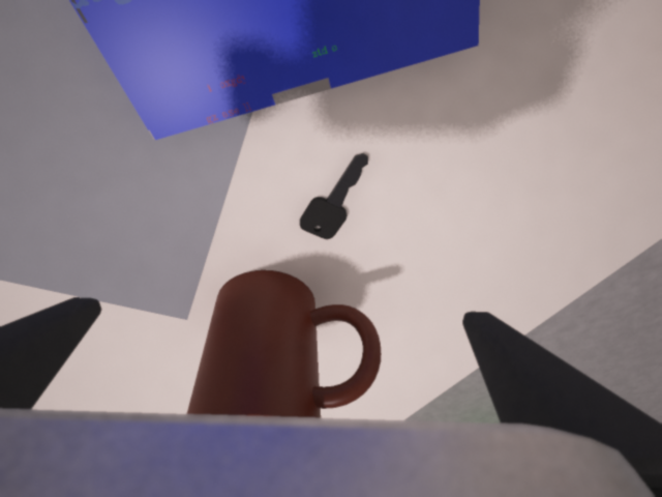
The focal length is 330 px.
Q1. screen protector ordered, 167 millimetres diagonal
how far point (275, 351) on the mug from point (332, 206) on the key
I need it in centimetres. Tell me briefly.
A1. My estimate is 7.8 cm.

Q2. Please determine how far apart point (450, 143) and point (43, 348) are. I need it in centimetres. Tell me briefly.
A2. Close to 16.6 cm.

